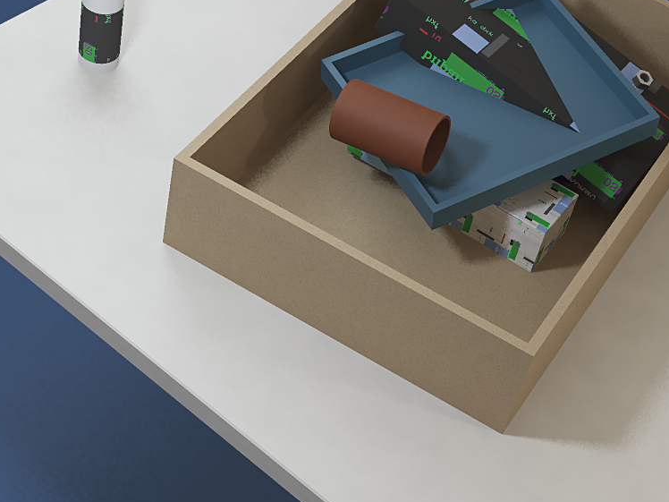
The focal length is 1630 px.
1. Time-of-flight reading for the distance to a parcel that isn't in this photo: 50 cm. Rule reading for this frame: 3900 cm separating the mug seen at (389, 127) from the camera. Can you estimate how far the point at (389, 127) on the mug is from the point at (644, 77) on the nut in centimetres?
38 cm
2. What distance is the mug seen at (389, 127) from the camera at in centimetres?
It looks closer to 164 cm, so I'd double-check that 3900 cm.
